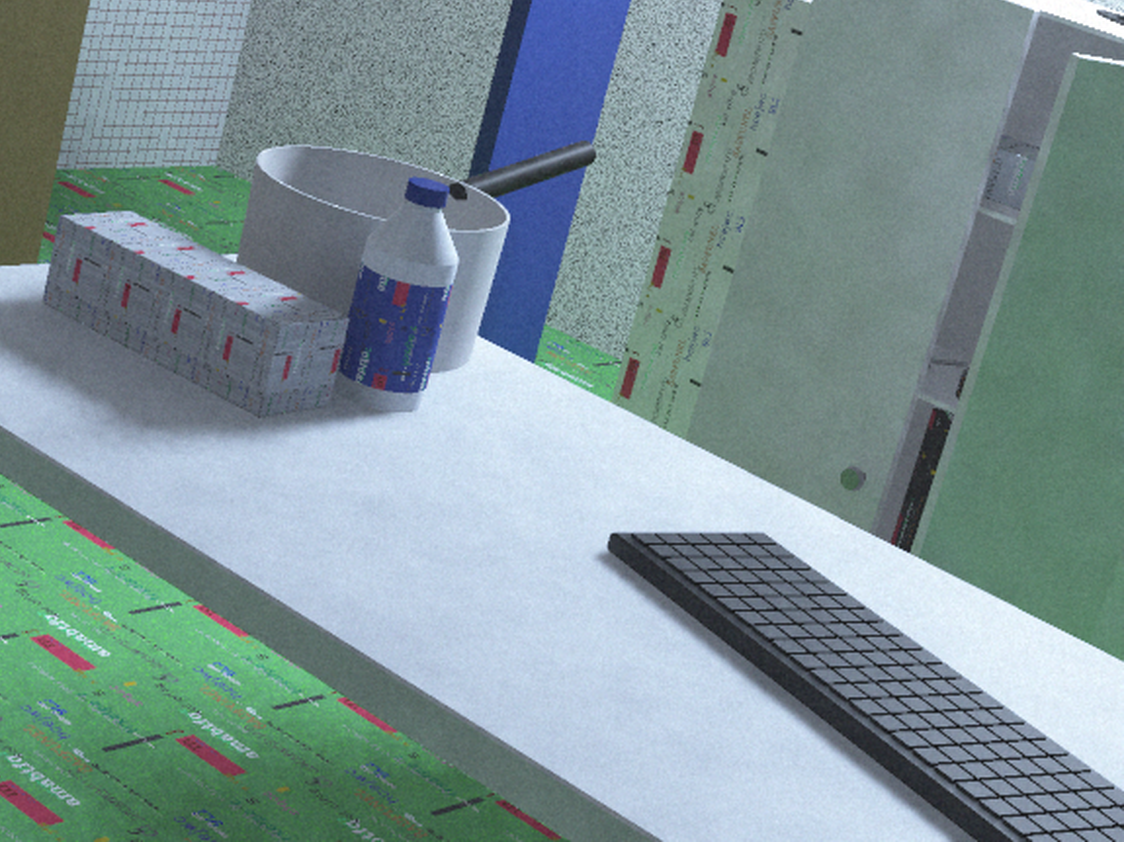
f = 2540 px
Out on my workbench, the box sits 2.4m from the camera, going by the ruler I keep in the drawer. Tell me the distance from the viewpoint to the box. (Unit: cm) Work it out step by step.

Depth = 240.0 cm, as given
Answer: 240.0 cm
